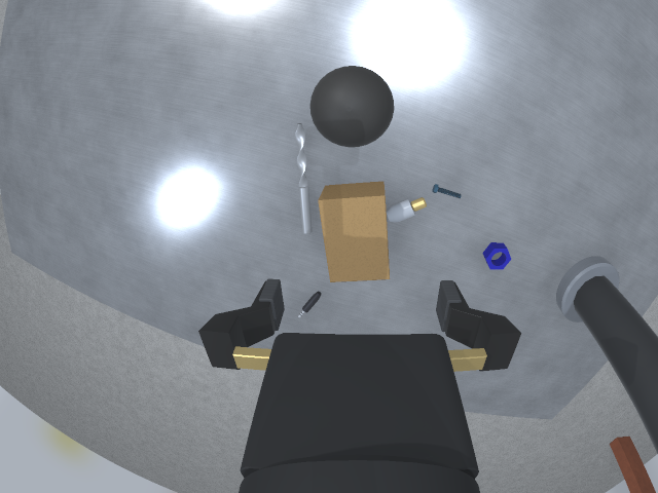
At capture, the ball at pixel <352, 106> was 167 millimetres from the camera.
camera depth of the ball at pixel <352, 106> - 167 millimetres.
